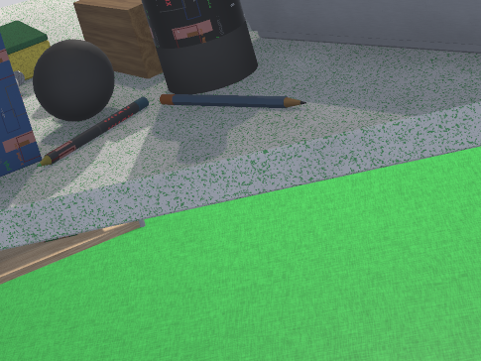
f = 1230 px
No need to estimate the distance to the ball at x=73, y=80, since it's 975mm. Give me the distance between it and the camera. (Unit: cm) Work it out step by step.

Depth = 97.5 cm (given)
So the depth is 97.5 cm.
